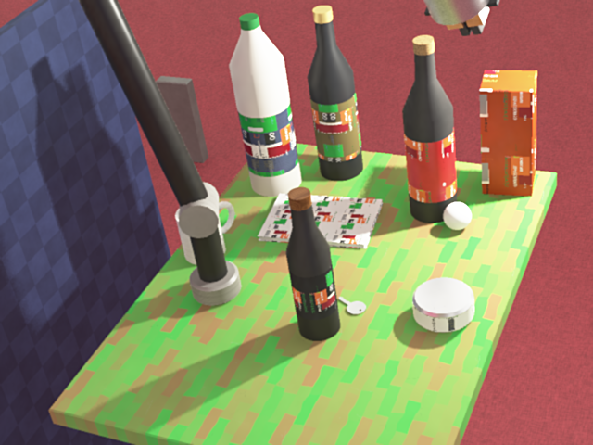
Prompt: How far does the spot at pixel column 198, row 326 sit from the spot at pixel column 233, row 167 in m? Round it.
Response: 1.9 m.

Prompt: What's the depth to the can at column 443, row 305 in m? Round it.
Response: 1.4 m.

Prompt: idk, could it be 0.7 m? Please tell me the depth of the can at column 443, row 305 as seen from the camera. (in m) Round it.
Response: 1.4 m.

